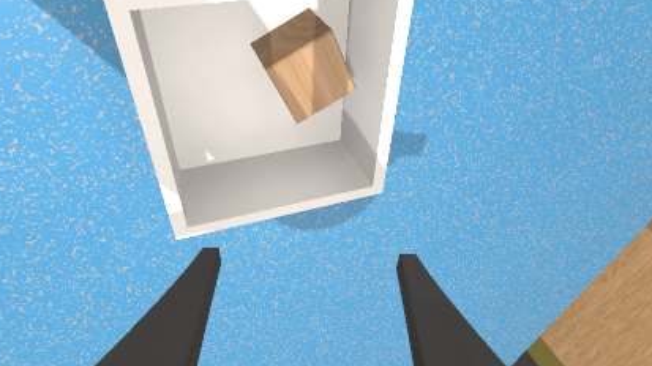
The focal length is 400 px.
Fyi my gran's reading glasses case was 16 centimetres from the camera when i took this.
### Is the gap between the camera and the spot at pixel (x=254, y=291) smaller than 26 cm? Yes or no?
No.

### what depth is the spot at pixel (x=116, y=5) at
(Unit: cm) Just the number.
11.9

